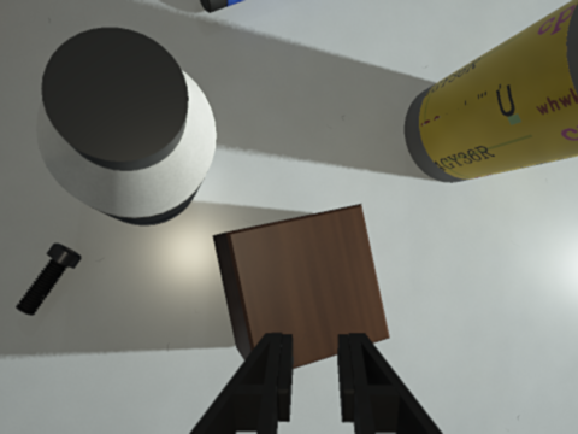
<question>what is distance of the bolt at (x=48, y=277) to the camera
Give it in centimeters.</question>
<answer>Approximately 17.7 centimetres.</answer>
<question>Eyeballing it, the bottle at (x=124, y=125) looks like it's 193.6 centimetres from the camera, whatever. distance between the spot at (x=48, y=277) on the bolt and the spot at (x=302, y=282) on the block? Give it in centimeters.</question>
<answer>Close to 10.4 centimetres.</answer>
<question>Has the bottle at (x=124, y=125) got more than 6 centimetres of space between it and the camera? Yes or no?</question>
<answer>yes</answer>
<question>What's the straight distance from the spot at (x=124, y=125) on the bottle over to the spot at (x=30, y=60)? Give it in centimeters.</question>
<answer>Somewhere around 12.9 centimetres.</answer>
